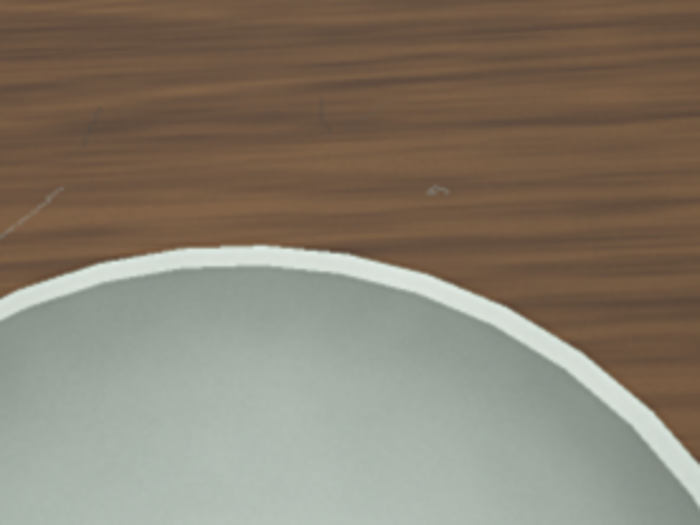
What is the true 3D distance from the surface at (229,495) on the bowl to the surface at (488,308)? approximately 49 millimeters
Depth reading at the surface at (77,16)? approximately 270 millimeters
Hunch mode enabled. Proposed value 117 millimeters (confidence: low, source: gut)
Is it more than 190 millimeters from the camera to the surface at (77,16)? yes
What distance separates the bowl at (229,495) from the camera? approximately 193 millimeters
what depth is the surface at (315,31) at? approximately 265 millimeters
